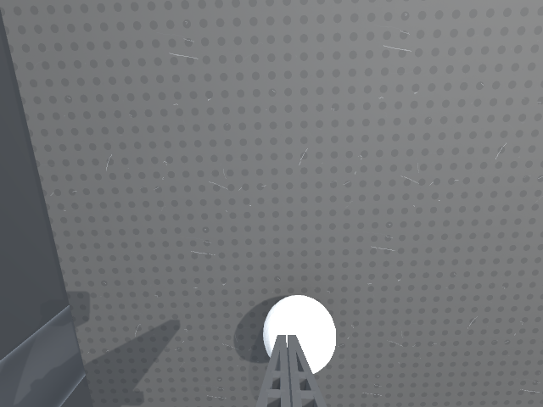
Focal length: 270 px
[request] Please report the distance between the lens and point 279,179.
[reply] 8.3 in.
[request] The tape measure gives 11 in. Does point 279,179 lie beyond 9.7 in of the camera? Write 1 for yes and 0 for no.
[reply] 1
